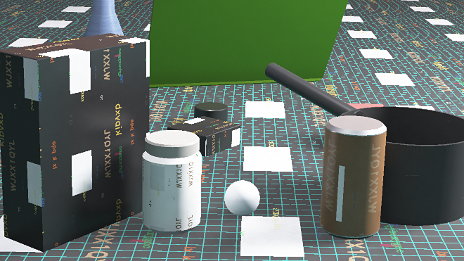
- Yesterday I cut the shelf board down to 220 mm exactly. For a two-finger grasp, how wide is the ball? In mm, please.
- 38 mm
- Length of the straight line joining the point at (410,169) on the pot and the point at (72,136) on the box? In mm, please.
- 364 mm
